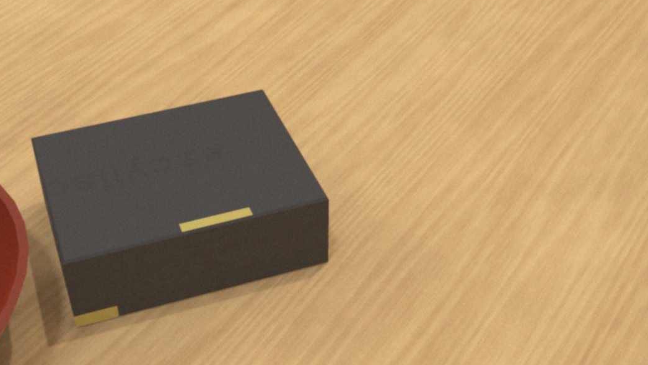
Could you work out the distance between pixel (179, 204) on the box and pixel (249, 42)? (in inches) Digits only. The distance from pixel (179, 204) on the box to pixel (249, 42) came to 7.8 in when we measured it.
7.8
